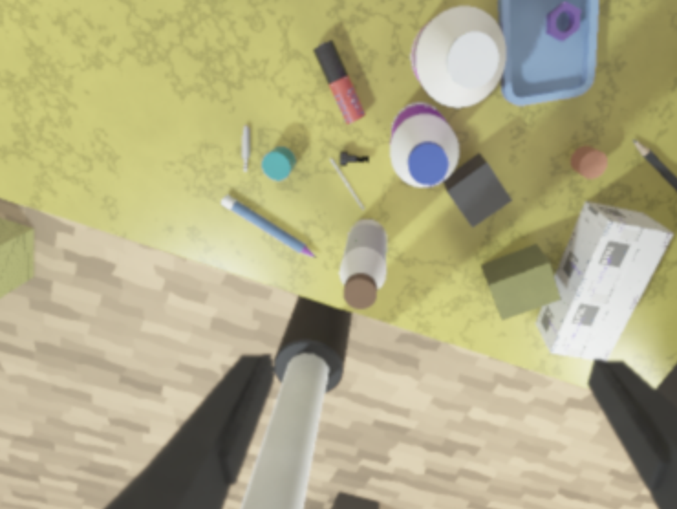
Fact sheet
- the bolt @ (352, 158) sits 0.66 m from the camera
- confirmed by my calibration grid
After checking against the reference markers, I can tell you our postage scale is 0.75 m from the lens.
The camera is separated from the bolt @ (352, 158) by 0.66 m.
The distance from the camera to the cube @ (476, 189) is 0.606 m.
